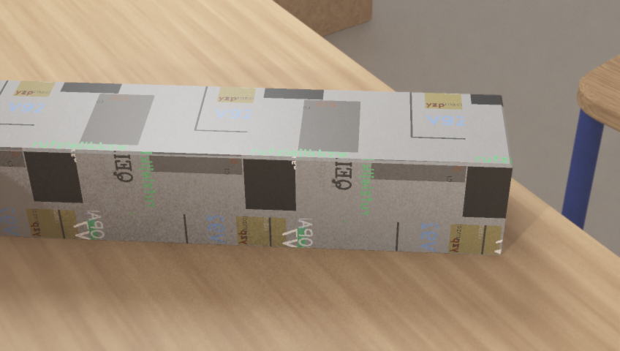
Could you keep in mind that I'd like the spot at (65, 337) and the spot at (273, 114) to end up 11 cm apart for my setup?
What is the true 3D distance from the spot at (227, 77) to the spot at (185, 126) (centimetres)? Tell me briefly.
approx 9.6 cm

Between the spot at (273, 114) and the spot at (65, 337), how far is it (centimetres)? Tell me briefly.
Roughly 9.4 cm in a straight line.

